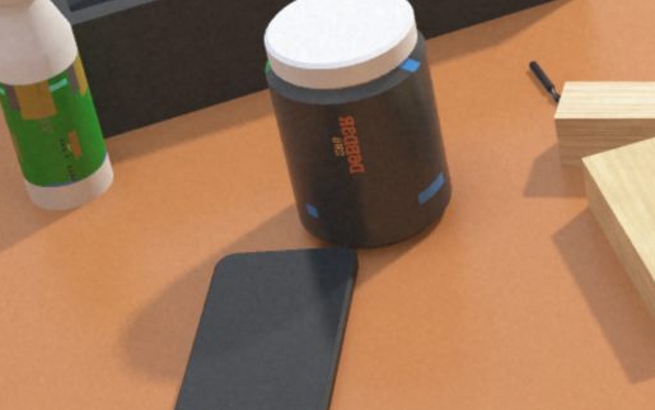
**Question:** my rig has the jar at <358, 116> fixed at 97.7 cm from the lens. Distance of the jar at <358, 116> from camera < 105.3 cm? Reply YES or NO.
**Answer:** YES.

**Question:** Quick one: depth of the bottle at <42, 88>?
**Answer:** It's 105.5 cm away.

